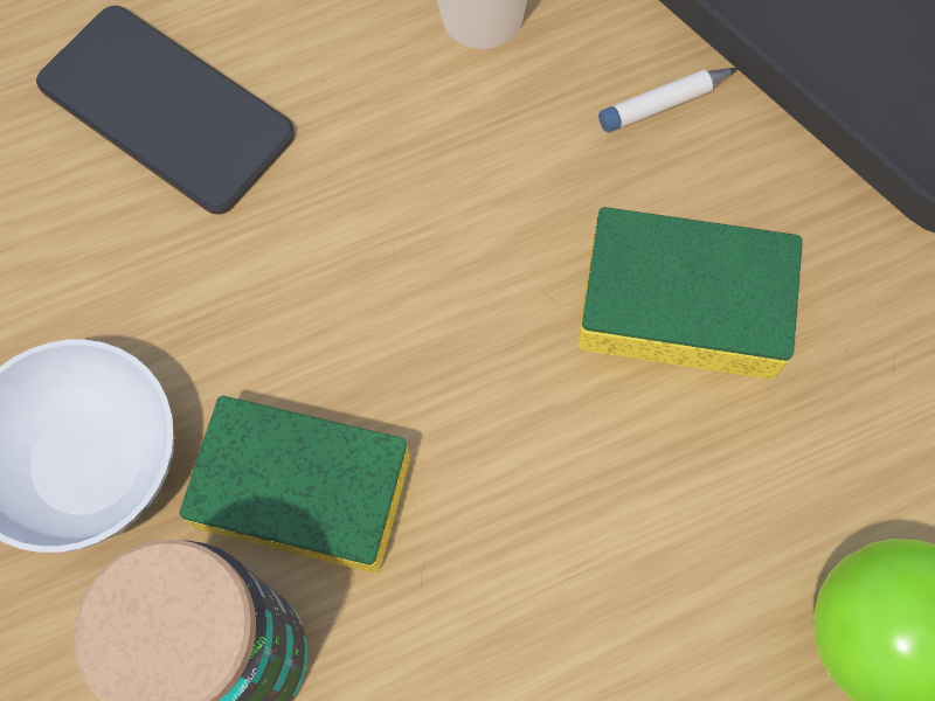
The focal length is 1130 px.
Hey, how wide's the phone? 72 millimeters.
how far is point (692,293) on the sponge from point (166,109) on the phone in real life 322 millimeters.
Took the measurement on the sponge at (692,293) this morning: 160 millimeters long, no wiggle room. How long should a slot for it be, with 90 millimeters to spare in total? 250 millimeters.
